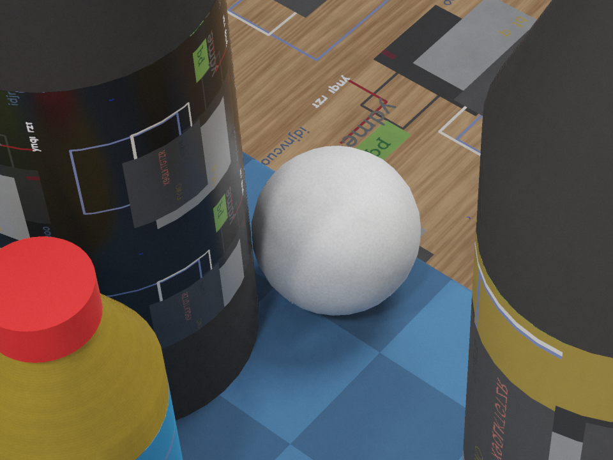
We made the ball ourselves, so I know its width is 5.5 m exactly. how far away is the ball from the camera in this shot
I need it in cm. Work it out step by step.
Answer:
5.5 m can't be right, so I'll go by the picture.
Physical size: about 5.5 cm
Edge pixels: (276, 290), (395, 171)
Size in the image = sqrt((395 - 276)^2 + (290 - 171)^2) = 168 px
Focal length: about 1630 px
Distance from the camera = focal length * physical size / size in the image = 1630 * 5.5 / 168 = 53.4 cm
